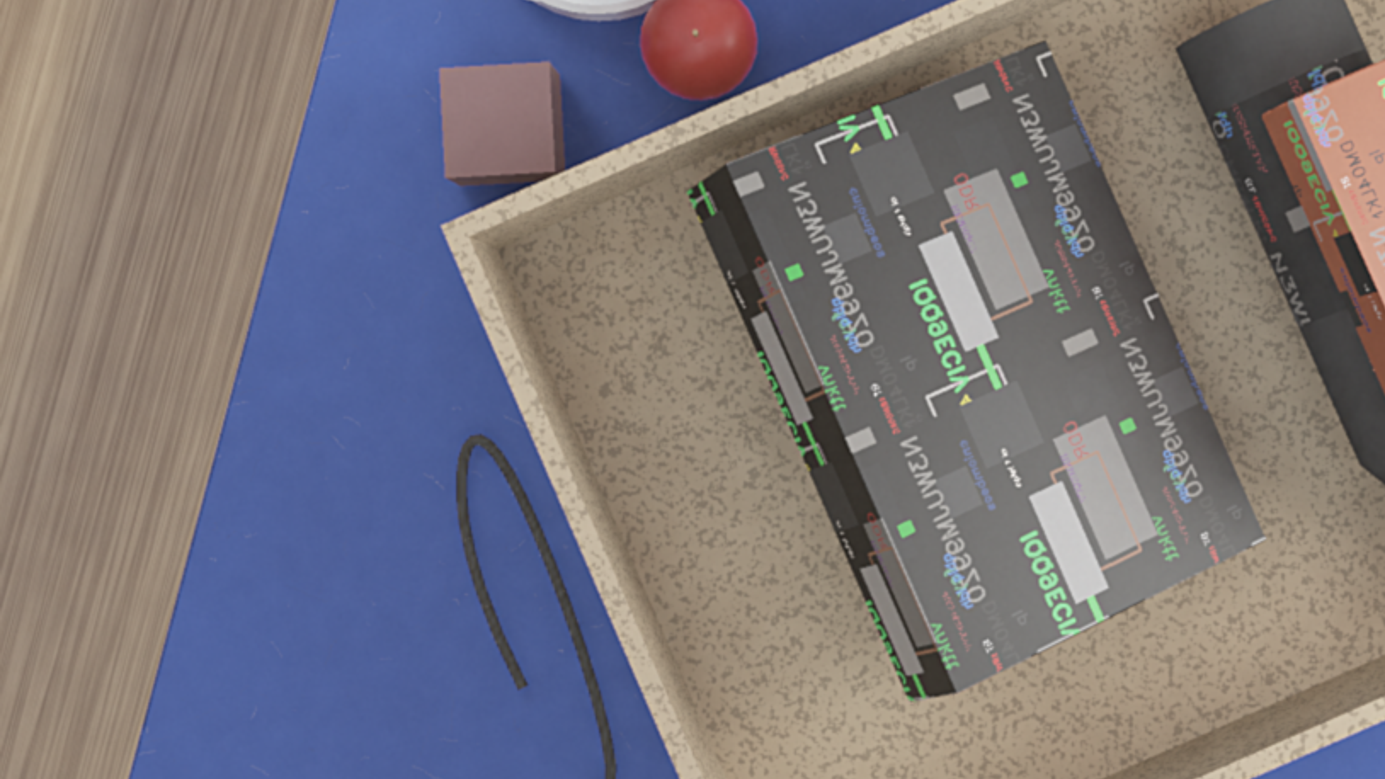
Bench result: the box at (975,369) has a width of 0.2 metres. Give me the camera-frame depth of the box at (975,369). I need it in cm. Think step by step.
Real size = 20.0 cm (from the question)
Edges: (798, 447), (1156, 291)
Apparent size = sqrt((1156 - 798)^2 + (447 - 291)^2) = 391 px
Focal length ≈ 2880 px
Distance from the camera = focal length * real size / apparent size = 2880 * 20.0 / 391 = 147.3 cm
